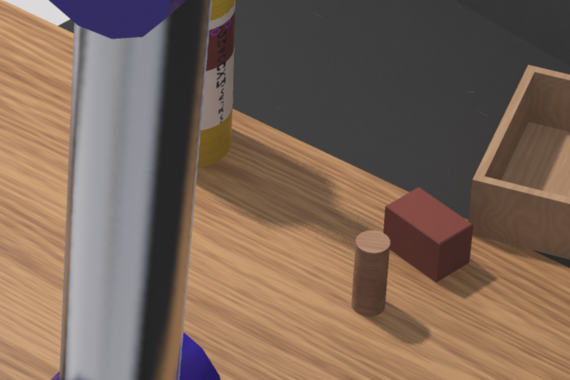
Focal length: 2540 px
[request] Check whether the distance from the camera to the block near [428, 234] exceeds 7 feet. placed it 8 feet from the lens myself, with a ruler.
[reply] Yes
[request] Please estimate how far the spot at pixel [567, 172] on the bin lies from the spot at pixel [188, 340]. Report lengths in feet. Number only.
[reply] 2
